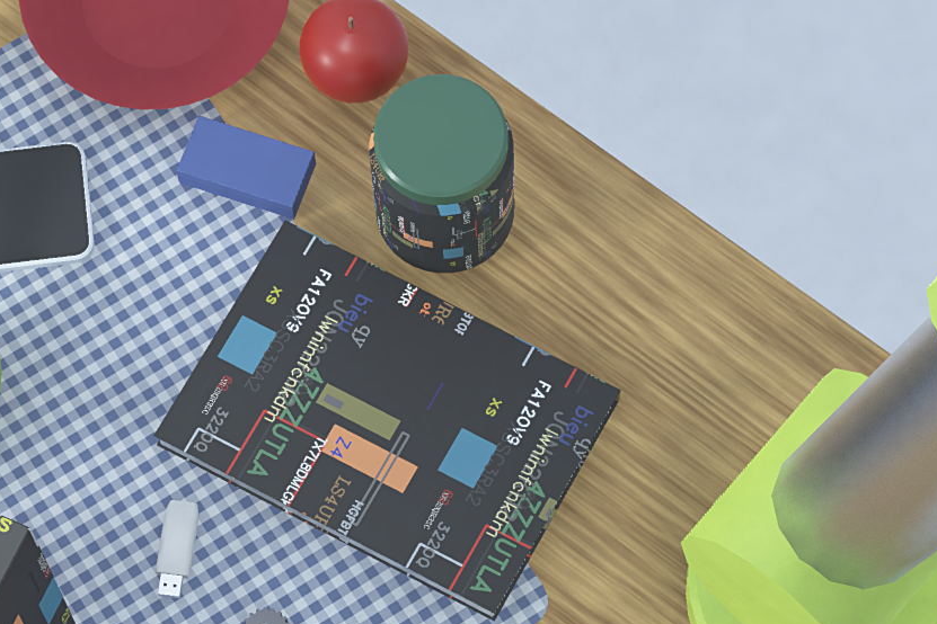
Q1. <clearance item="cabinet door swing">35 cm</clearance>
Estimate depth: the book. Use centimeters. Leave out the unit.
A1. 187

